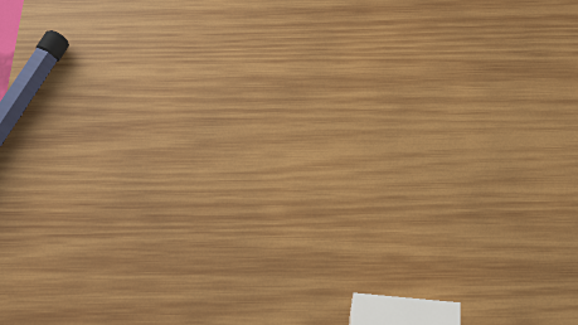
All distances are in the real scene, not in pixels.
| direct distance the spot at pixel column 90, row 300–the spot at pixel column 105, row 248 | 2 cm |
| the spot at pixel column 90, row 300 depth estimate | 27 cm |
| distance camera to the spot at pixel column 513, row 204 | 27 cm |
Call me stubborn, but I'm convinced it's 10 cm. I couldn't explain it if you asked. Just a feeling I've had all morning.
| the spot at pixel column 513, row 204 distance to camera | 27 cm |
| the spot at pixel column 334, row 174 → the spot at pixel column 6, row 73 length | 14 cm |
